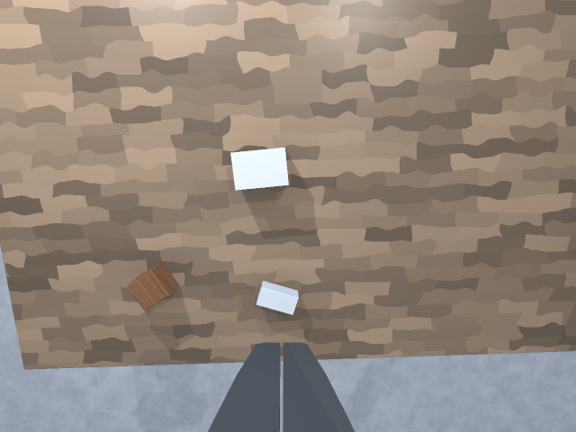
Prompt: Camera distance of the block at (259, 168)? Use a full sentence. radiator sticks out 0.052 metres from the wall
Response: Relative to the camera, the block at (259, 168) sits at a depth of 0.363 metres.

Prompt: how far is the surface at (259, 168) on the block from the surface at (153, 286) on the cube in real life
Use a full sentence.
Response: The direct distance between the surface at (153, 286) on the cube and the surface at (259, 168) on the block works out to 0.186 metres.

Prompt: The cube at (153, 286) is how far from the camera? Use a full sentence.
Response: The camera is separated from the cube at (153, 286) by 0.389 metres.

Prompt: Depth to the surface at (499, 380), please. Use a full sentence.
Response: The distance from the camera to the surface at (499, 380) is 1.336 metres.

